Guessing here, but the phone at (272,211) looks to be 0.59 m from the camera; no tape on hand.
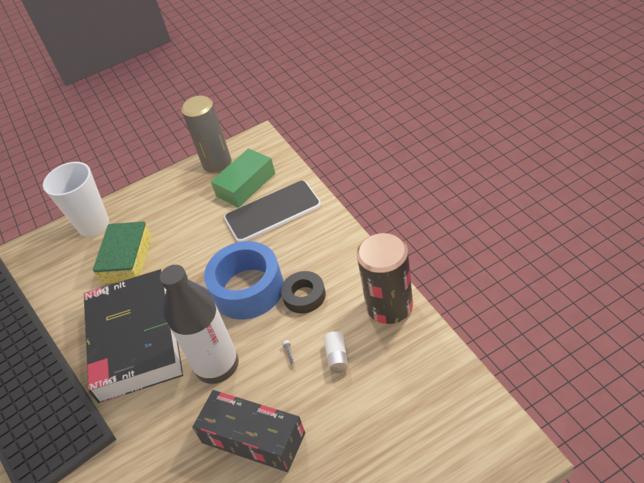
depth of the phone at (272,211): 1.14 m
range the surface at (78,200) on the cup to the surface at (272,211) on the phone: 0.3 m
